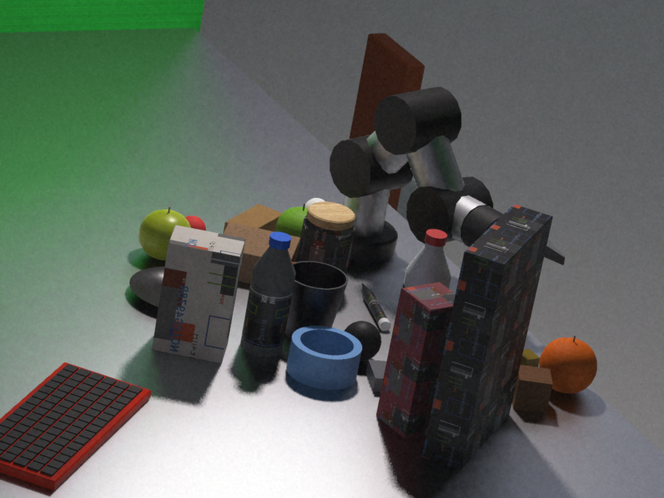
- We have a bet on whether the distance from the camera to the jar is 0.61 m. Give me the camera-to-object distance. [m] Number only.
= 4.2
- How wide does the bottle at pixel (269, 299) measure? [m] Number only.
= 0.06
